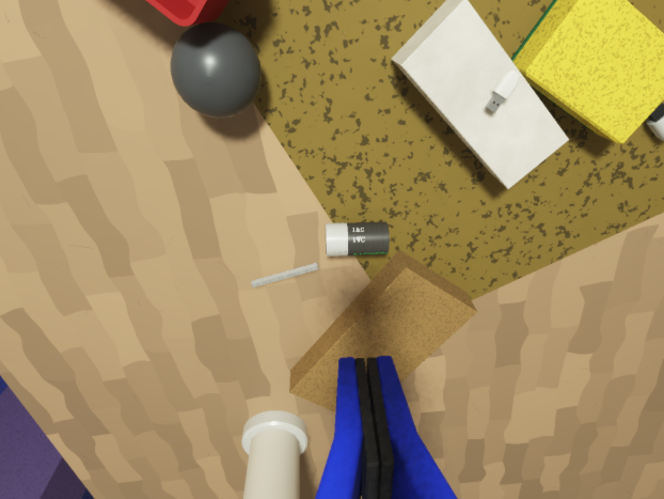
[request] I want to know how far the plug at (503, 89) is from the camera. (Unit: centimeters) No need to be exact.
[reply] Estimated at 31 cm.
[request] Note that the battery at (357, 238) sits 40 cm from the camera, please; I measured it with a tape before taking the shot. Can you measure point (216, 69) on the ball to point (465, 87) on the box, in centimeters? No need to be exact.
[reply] I get 19 cm.
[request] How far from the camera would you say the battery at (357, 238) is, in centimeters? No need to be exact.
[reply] The camera is 40 cm from the battery at (357, 238).
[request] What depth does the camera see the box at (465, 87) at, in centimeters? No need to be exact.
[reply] 32 cm.
